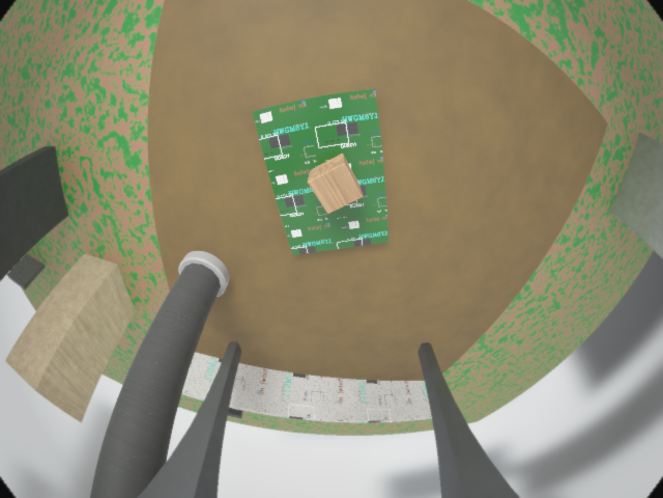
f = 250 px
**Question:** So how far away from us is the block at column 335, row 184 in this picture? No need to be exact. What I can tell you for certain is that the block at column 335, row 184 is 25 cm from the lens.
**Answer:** The z-distance from the camera to the block at column 335, row 184 is 25 cm.

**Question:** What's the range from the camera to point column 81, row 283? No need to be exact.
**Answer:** Seen from the camera, point column 81, row 283 lies at a depth of 106 cm.

